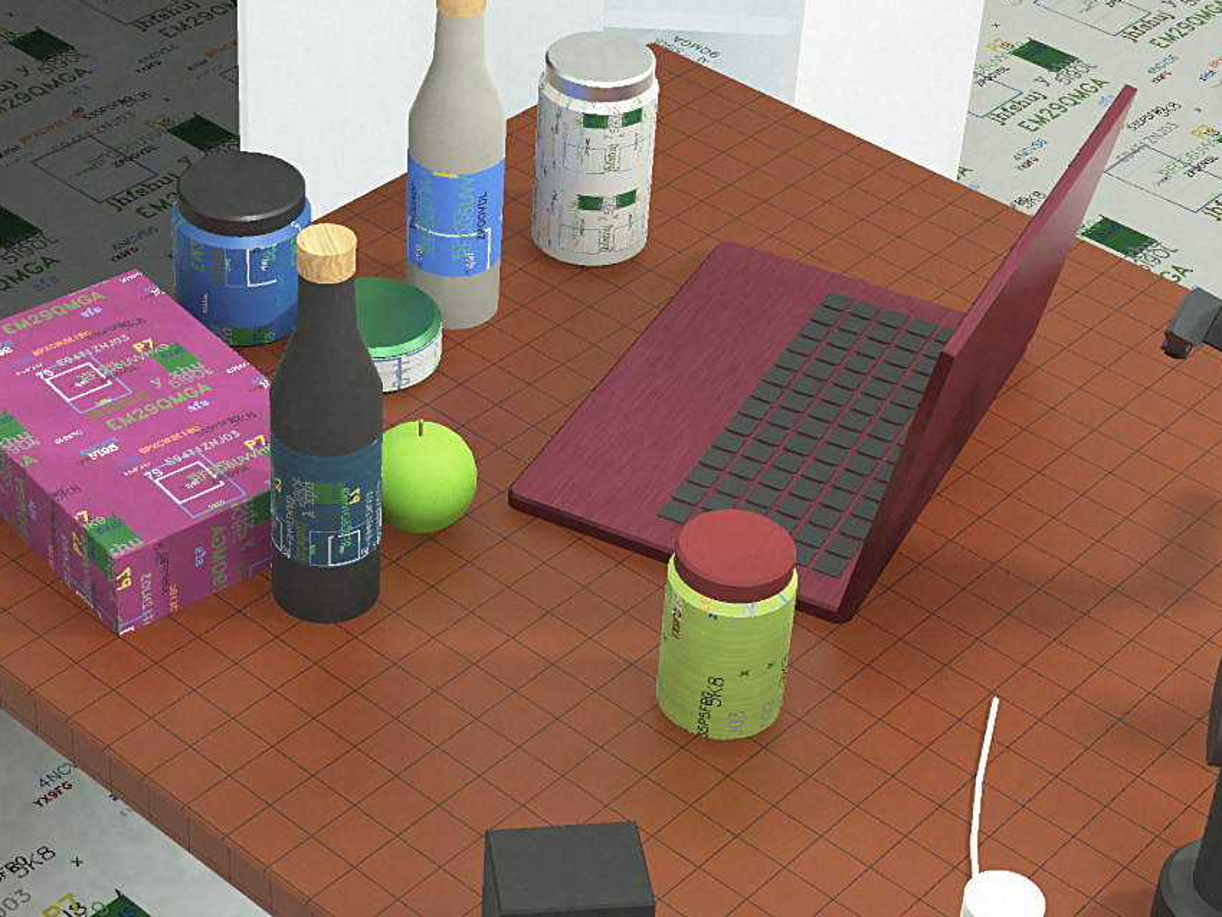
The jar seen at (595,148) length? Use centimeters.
15 centimetres
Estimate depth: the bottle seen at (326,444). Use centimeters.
143 centimetres
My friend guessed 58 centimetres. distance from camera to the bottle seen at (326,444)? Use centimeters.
143 centimetres
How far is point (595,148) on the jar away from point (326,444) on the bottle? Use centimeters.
39 centimetres
